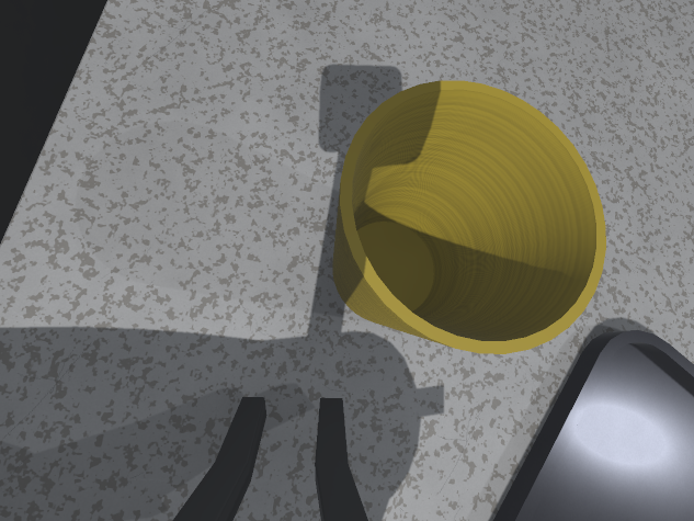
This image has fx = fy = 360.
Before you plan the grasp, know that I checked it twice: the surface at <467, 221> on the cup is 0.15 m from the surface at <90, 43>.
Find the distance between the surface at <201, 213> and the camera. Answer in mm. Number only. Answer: 125
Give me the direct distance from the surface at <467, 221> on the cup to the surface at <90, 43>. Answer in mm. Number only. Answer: 150
